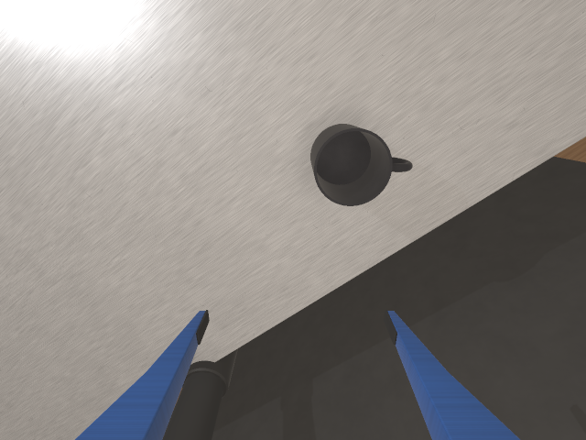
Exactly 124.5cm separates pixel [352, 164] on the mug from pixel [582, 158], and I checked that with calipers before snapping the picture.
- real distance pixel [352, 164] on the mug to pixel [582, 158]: 124.5cm
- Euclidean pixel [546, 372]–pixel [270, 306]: 49.8cm
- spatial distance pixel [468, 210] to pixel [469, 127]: 69.4cm
